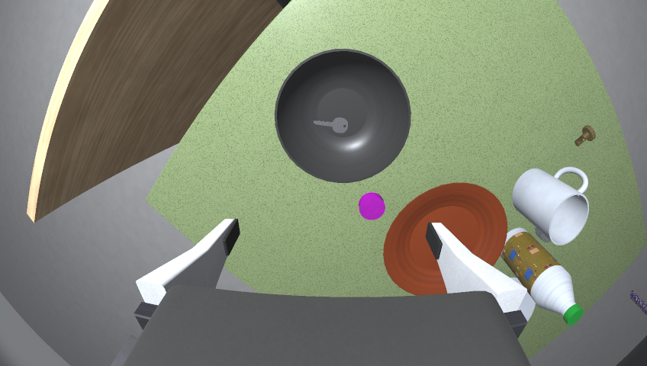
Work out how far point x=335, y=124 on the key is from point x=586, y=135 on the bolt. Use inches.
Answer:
17.4 inches
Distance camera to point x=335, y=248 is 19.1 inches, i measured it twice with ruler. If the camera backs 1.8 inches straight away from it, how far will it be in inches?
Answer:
20.9 inches
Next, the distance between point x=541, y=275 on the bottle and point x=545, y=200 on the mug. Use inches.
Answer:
4.5 inches
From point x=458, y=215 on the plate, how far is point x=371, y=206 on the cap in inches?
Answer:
6 inches
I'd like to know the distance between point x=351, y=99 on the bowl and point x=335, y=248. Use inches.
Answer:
9.6 inches
